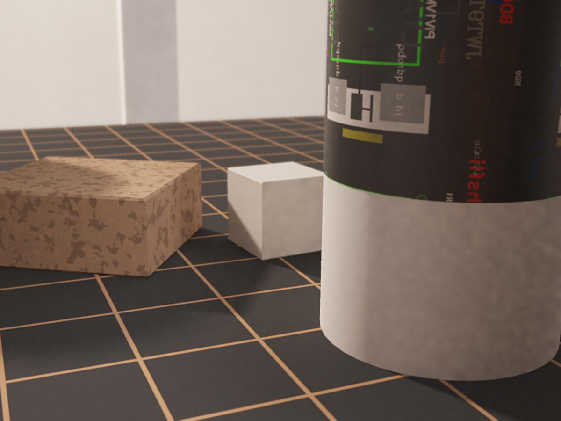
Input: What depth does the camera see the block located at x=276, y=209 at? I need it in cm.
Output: 23.3 cm
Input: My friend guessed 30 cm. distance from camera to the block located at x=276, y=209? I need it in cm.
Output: 23.3 cm
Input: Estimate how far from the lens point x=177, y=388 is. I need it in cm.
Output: 15.2 cm
